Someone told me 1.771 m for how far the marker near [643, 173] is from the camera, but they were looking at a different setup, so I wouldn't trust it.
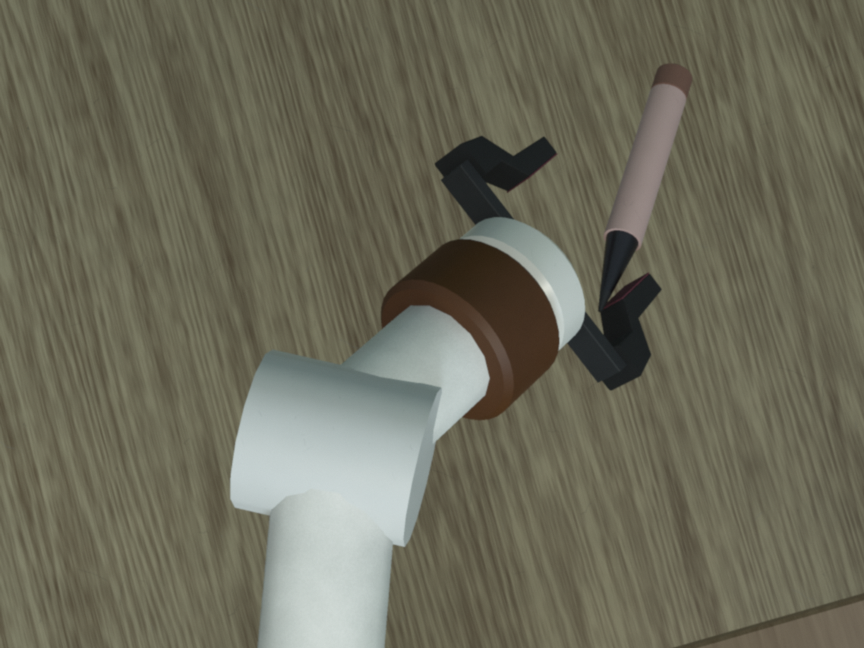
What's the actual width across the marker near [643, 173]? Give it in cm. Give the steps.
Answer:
Depth ≈ 94.9 cm
Opposite edges: (620, 182), (657, 193)
Size in the image = √((657 − 620)² + (193 − 182)²) = 39 px
Focal length ≈ 2000 px
Physical size = depth × size in the image ÷ focal length = 94.9 × 39 ÷ 2000 = 1.9 cm
